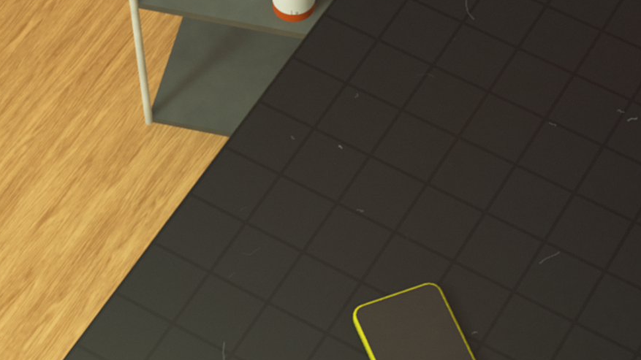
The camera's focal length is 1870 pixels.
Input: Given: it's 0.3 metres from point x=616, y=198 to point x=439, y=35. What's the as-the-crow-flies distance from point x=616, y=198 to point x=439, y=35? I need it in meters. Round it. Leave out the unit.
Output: 0.3
